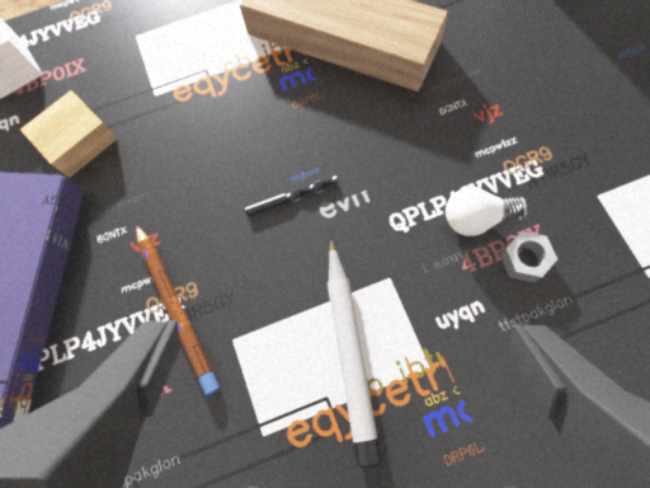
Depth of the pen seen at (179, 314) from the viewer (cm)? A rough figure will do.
29cm
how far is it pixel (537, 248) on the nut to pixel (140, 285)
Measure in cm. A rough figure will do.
25cm
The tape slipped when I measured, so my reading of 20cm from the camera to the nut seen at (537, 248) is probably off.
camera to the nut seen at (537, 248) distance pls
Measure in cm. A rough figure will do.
29cm
